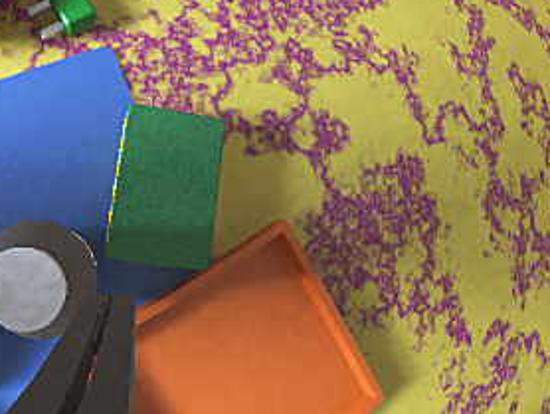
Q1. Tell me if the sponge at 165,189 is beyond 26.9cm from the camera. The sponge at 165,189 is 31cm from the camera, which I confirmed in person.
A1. Yes

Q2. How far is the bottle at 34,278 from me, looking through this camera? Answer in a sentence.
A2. The depth is 15.9cm.

